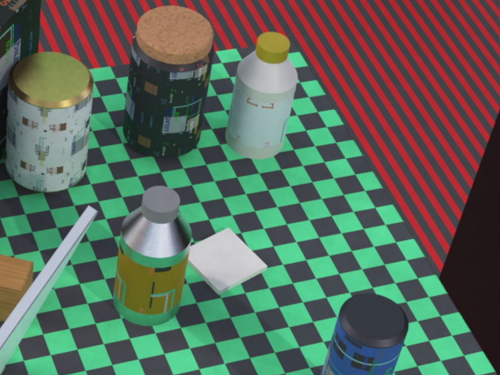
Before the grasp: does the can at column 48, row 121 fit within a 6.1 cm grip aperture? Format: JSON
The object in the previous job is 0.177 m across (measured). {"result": false}
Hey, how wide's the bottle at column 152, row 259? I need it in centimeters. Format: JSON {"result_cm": 5.6}
